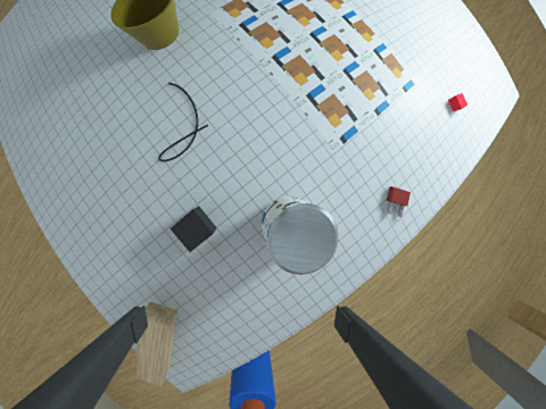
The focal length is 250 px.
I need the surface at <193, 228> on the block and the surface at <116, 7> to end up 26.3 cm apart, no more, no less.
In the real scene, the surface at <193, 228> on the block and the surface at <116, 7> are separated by 33.3 cm, point to point.
